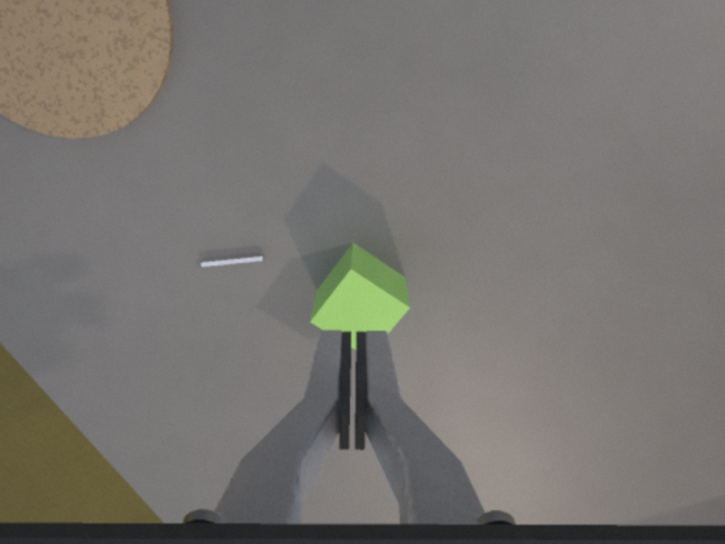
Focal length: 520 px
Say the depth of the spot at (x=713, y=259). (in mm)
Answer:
About 262 mm.
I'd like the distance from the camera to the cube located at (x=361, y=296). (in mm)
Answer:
About 236 mm.
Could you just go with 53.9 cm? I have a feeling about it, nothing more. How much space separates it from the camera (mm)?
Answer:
About 236 mm.
